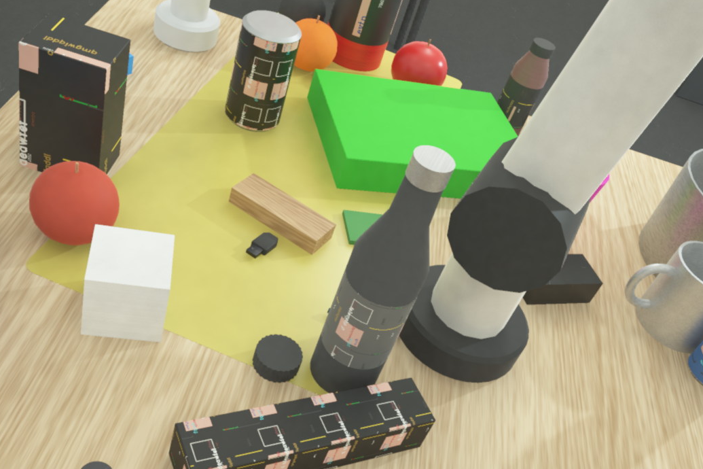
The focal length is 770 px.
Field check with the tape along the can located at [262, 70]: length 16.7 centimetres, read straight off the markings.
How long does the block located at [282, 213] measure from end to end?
It's 14 centimetres long.
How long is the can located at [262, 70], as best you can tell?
It's 16.7 centimetres long.
